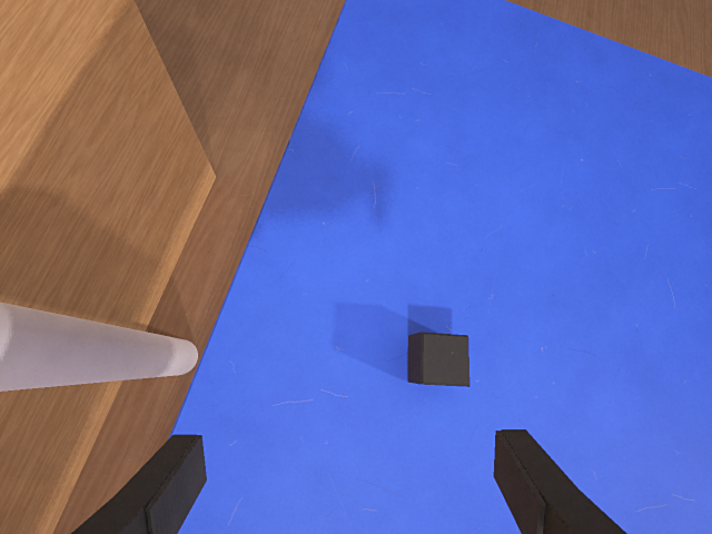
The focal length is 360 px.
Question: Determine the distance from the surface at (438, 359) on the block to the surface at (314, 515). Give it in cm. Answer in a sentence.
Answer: A straight line from the surface at (438, 359) on the block to the surface at (314, 515) would be 13.5 centimetres long.

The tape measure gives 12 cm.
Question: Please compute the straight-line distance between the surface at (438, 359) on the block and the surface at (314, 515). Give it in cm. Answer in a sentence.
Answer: Taking depth into account, the surface at (438, 359) on the block and the surface at (314, 515) are 12 centimetres apart.

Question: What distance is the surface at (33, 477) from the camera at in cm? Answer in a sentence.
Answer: Measured from the camera, the surface at (33, 477) is 60.4 centimetres away.

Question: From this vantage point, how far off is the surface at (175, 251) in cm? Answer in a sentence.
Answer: The surface at (175, 251) is at a depth of 85.9 centimetres.

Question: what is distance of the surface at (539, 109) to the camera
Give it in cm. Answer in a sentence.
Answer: The distance from the camera to the surface at (539, 109) is 32.3 centimetres.

